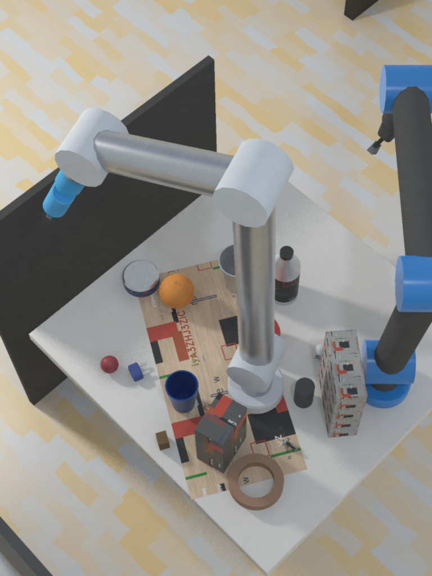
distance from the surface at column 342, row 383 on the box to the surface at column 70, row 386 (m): 1.15
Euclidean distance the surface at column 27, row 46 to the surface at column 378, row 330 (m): 1.9
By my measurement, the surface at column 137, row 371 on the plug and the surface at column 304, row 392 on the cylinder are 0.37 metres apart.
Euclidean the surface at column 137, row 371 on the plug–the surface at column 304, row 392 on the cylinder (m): 0.37
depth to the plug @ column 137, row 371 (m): 2.24
